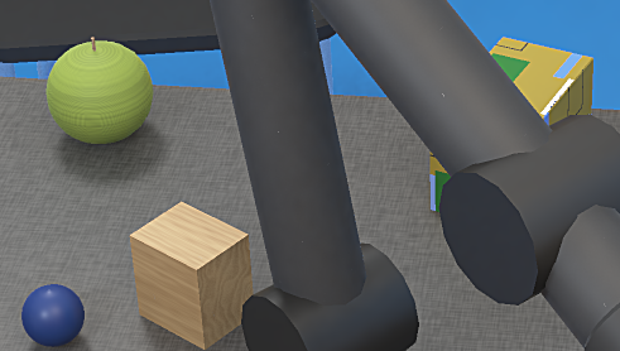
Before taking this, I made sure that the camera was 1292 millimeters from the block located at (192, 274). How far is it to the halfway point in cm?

64.6

